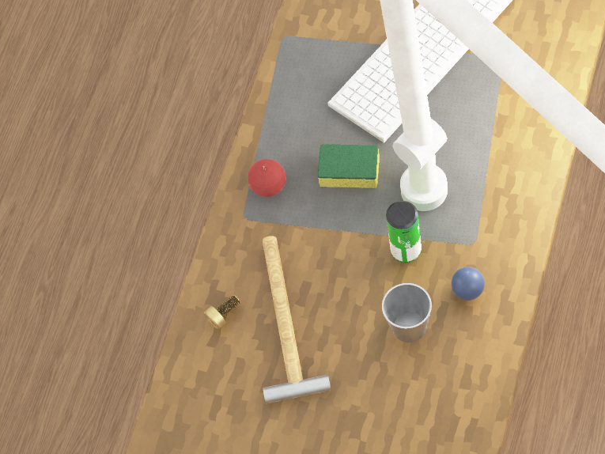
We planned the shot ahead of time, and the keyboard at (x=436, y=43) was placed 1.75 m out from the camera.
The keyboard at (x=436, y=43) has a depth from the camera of 1.75 m.
